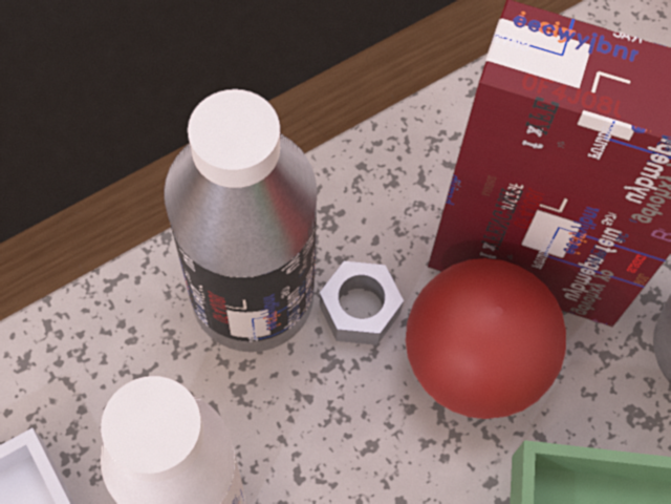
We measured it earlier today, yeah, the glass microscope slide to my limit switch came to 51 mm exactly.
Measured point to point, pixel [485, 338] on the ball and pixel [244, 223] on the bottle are 110 mm apart.
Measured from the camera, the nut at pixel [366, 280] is 493 mm away.
